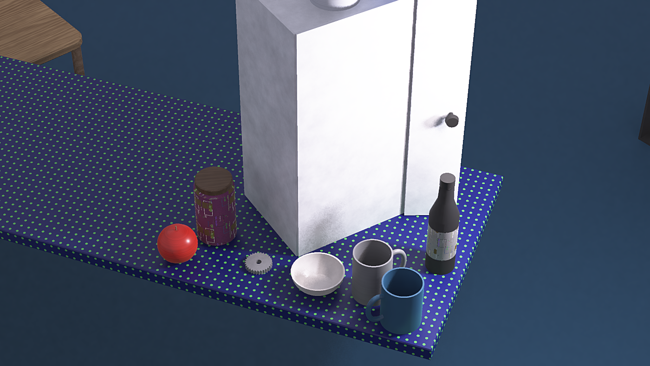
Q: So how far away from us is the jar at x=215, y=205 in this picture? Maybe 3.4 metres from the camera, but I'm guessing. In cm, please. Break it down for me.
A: True span ≈ 16.4 cm
Edges: (212, 167), (218, 245)
Span in the image = √((218 - 212)² + (245 - 167)²) = 78 px
Focal length ≈ 1280 px
Distance from the camera = focal length × true span / span in the image = 1280 × 16.4 / 78 = 269.1 cm
